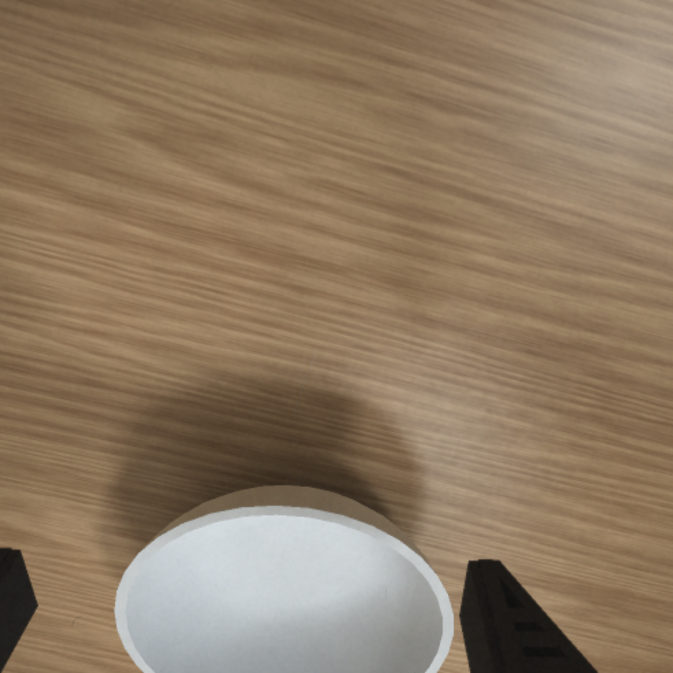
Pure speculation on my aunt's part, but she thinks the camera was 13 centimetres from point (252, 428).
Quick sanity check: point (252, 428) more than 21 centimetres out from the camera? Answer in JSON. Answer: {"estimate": false}
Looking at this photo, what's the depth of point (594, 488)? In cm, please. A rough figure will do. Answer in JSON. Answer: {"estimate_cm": 17}
